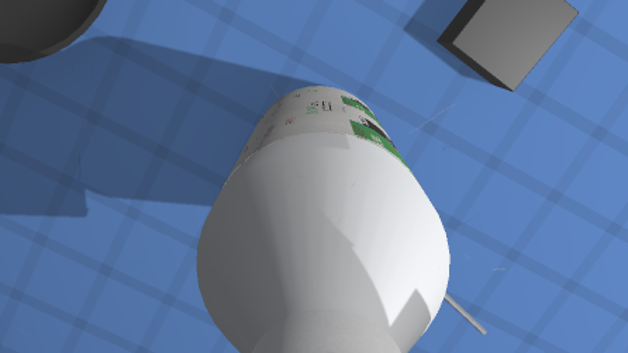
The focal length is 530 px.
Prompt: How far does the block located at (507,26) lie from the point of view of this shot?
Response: Approximately 22.5 centimetres.

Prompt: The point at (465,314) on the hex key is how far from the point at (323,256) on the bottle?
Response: Somewhere around 21.1 centimetres.

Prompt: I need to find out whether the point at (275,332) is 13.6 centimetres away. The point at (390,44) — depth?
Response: Close to 25.6 centimetres.

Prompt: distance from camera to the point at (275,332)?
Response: It's roughly 9.3 centimetres from the lens.

